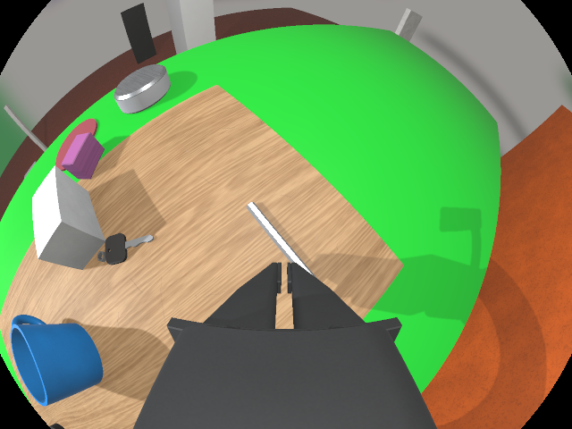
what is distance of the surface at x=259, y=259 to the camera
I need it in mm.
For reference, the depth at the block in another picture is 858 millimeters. 150 millimeters, roughly.
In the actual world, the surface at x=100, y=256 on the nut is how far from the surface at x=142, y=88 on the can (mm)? 201 millimeters or so.
